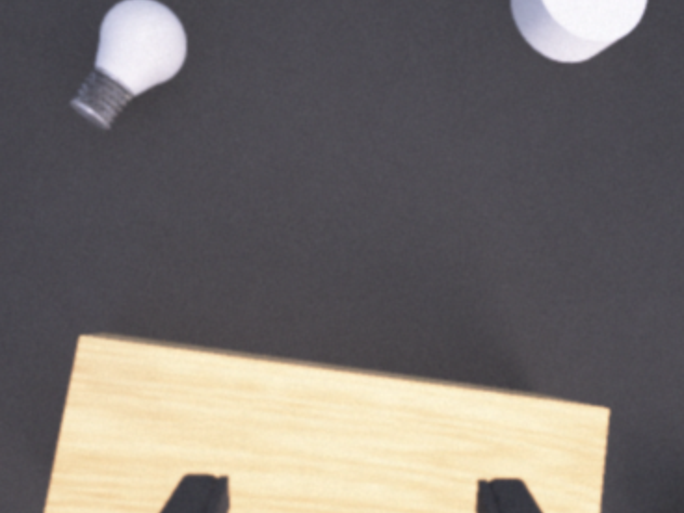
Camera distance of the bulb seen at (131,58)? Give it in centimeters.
Estimated at 19.8 cm.
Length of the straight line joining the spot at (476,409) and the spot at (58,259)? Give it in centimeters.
Around 14.1 cm, point to point.
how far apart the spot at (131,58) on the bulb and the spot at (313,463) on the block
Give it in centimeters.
About 13.3 cm, straight-line.
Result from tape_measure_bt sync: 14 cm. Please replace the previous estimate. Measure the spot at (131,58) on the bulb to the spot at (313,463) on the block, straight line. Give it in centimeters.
No need to estimate: it's 14 cm.
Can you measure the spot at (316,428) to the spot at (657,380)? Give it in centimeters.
I get 16.1 cm.
